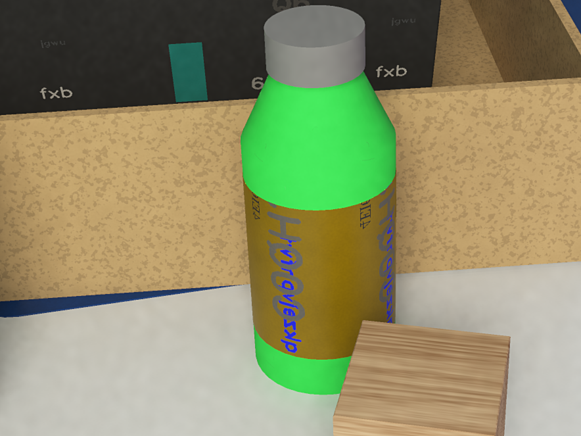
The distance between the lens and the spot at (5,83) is 55 cm.
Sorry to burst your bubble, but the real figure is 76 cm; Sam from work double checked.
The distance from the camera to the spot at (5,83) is 76 cm.
